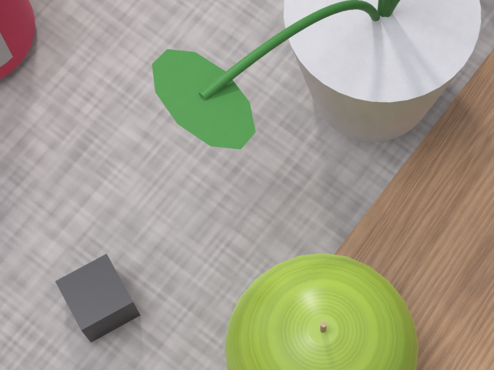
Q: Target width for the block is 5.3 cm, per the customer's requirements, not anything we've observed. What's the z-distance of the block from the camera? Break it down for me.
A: Actual span ~ 2.6 cm
Edges: (72, 312), (123, 284)
Span in pixels = sqrt((123 - 72)**2 + (312 - 284)**2) = 58 px
Focal length ~ 1180 px
Distance from the camera = focal length * actual span / span in pixels = 1180 * 2.6 / 58 = 52.9 cm
